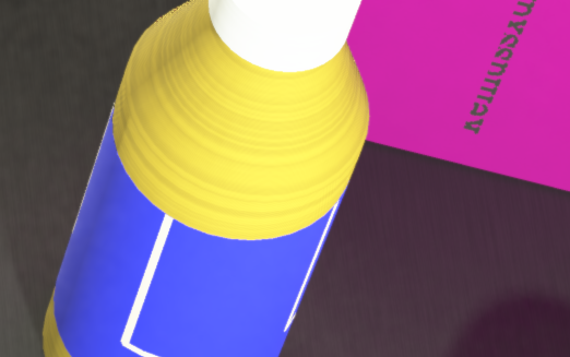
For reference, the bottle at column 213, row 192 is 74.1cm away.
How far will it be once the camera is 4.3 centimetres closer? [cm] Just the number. 69.8
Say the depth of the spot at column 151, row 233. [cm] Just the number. 75.6
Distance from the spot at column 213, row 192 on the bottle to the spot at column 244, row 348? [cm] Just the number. 4.7
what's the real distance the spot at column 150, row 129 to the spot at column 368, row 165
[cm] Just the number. 10.6
